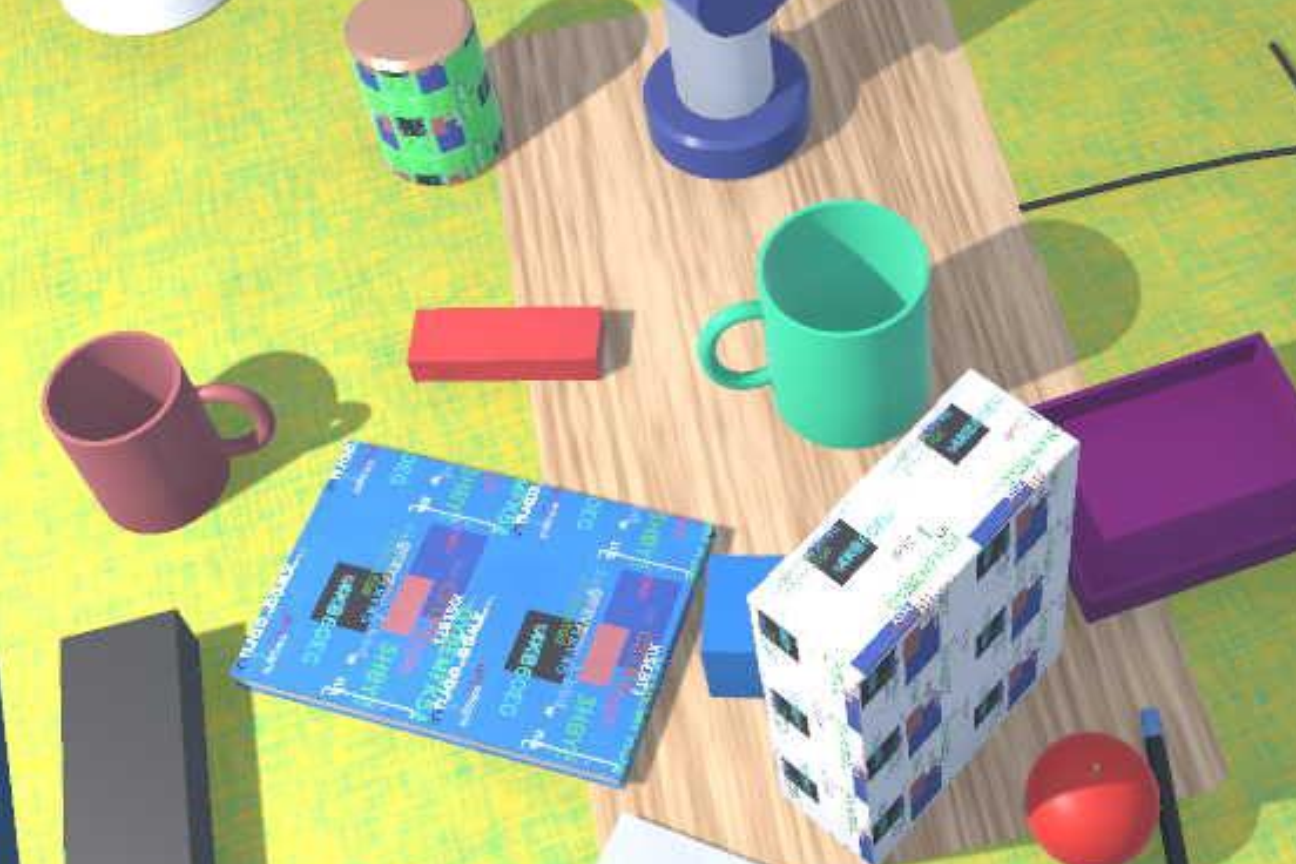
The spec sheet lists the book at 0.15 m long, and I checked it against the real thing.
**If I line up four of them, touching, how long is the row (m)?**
0.6 m

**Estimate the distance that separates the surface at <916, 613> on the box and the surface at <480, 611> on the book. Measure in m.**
0.22 m

